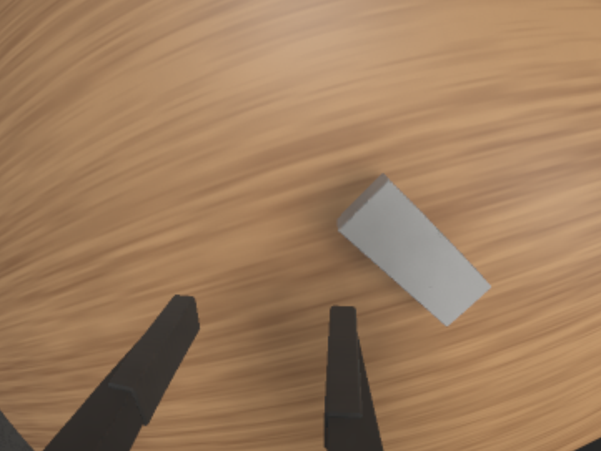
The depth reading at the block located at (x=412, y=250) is 151 millimeters.
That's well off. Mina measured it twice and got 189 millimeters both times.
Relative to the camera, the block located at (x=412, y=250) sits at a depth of 189 millimeters.
